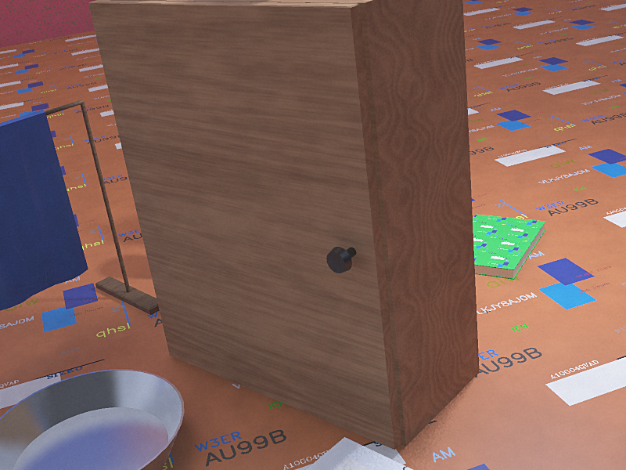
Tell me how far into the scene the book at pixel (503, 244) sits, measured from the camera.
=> 52.3 in
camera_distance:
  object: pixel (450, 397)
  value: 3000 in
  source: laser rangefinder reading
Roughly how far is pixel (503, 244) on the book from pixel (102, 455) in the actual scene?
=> 27.6 in
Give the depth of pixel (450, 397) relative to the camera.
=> It looks closer to 39.5 in, so I'd double-check that 3000 in.
